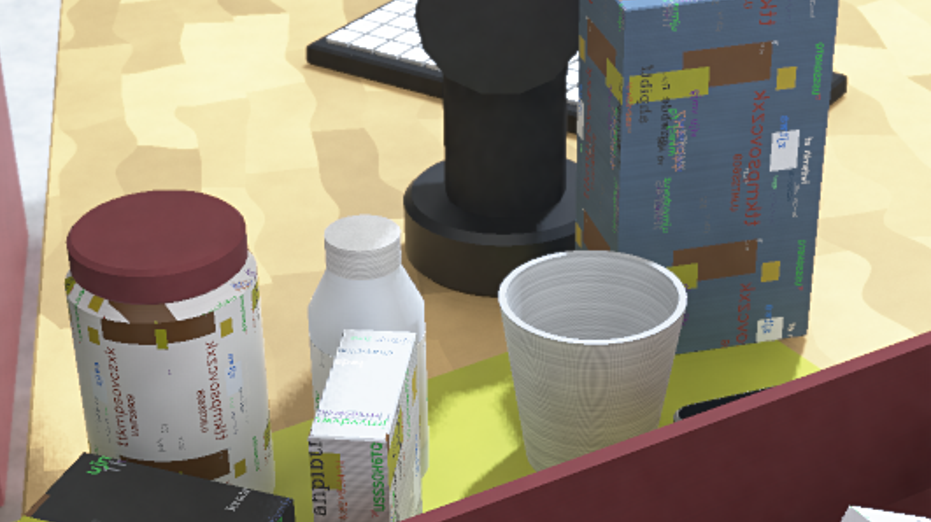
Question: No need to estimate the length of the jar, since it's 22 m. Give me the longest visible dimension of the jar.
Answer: It looks closer to 0.109 m, so I'd double-check that 22 m.

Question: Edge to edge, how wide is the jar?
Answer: 0.071 m.

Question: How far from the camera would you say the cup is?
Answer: 0.716 m.

